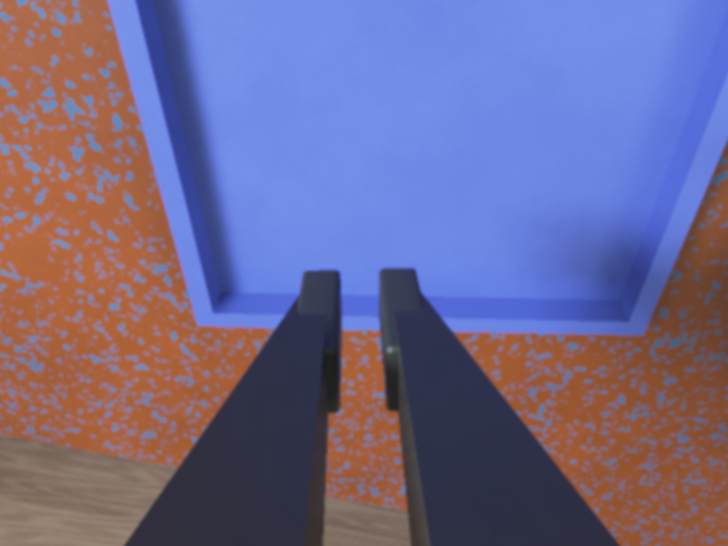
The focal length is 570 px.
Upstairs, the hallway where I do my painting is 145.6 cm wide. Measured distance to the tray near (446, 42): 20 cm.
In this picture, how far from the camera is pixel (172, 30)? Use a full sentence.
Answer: Pixel (172, 30) is at a depth of 20 cm.
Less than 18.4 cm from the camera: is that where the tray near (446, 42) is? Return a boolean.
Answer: false
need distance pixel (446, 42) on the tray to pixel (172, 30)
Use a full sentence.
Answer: The distance from pixel (446, 42) on the tray to pixel (172, 30) is 9.9 cm.
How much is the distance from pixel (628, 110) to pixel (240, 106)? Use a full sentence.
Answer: The vector from pixel (628, 110) to pixel (240, 106) has a length of 15 cm.
